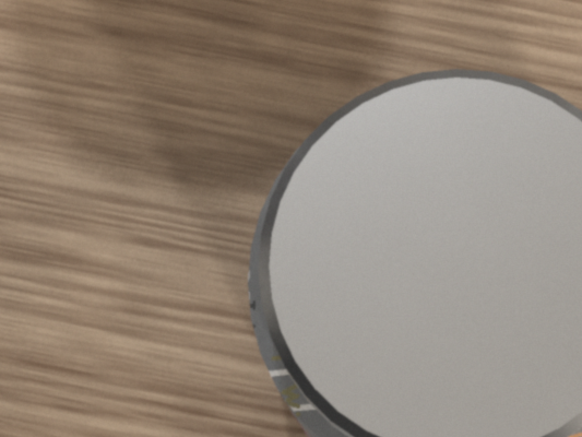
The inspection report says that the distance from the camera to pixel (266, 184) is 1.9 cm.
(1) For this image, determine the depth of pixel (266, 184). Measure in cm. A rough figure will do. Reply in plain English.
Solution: 1.9 cm can't be right. It looks like about 47 cm.
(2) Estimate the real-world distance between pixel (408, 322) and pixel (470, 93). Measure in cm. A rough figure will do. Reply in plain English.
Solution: Estimated: 4 cm.
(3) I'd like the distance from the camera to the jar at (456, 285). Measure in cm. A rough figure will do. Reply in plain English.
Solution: Roughly 37 cm.
